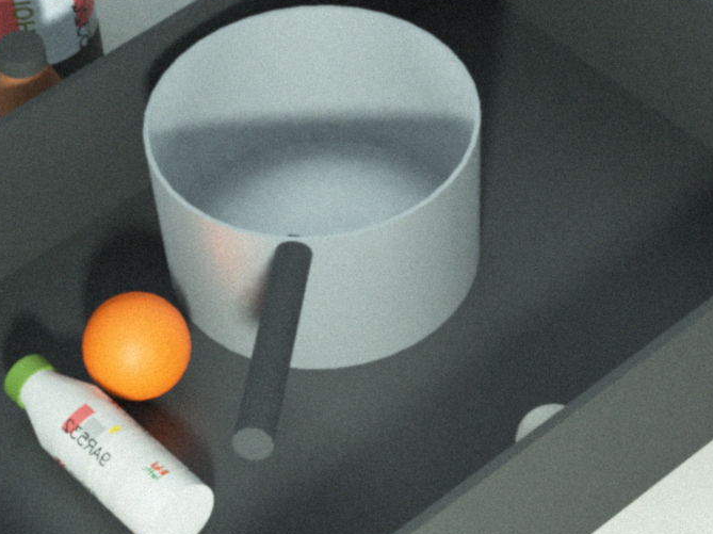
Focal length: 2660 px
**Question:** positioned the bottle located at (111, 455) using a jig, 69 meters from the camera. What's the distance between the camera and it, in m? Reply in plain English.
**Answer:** That 69 meters doesn't fit this picture. I'd estimate 1.5 meters.

